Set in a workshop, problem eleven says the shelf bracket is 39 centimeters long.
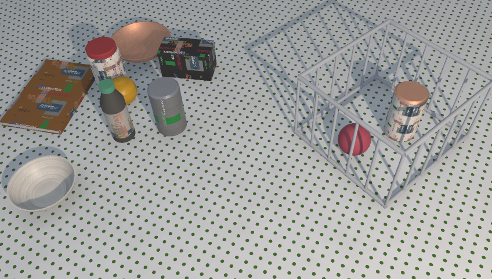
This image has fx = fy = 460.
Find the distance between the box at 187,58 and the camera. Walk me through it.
True size: about 14.1 cm
Opposite edges: (157, 56), (216, 60)
Size in the image = sqrt((216 - 157)^2 + (60 - 56)^2) = 59 px
Depth = focal length * true size / size in the image = 460 * 14.1 / 59 = 109.9 cm
